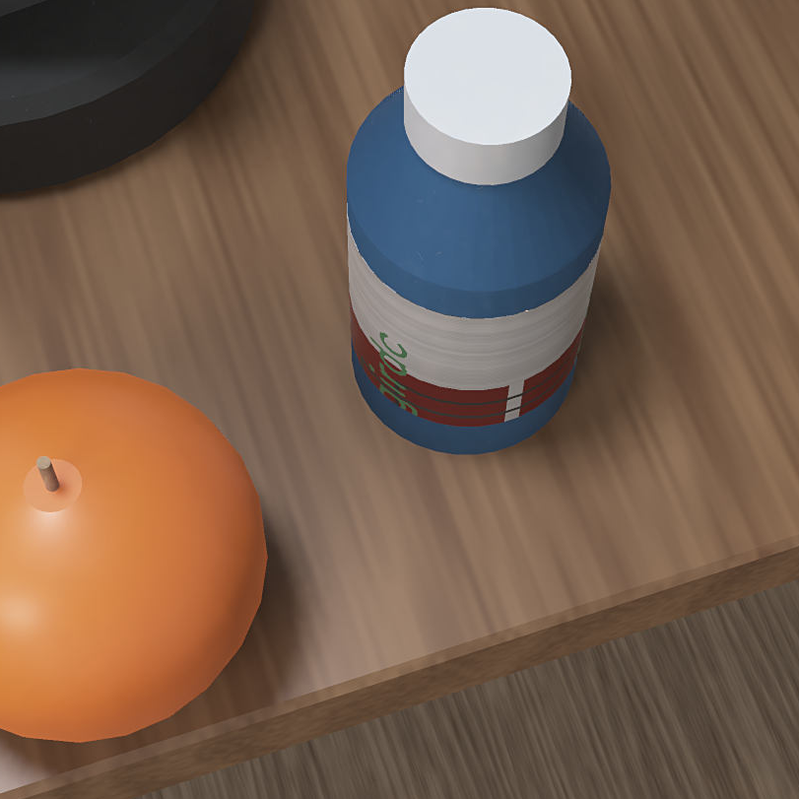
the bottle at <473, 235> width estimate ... 2 in
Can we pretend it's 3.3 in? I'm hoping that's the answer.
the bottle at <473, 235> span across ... 2 in
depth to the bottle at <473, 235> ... 13.5 in
